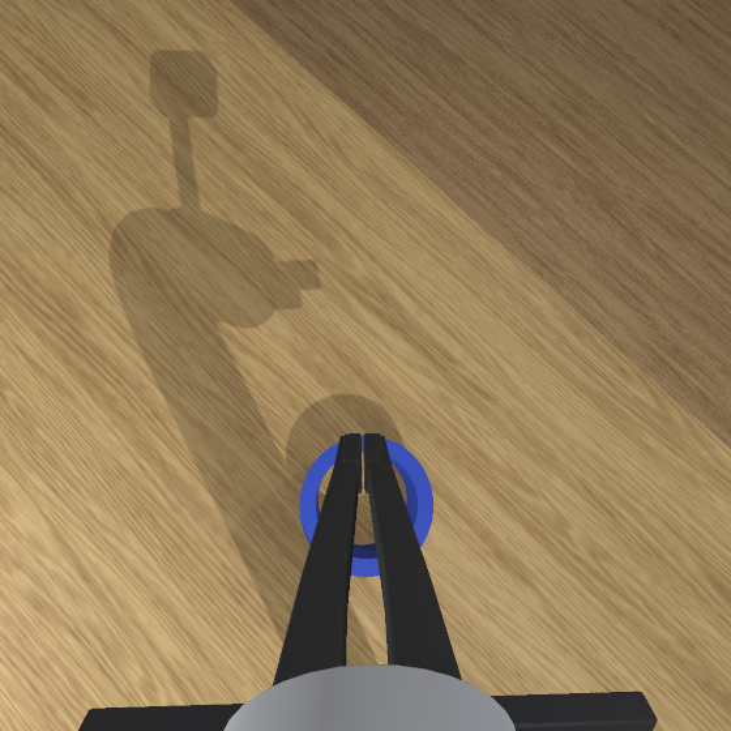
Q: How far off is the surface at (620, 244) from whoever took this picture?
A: 141cm
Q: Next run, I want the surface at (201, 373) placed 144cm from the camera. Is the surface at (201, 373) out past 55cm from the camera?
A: no
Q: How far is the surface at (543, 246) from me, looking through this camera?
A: 138cm
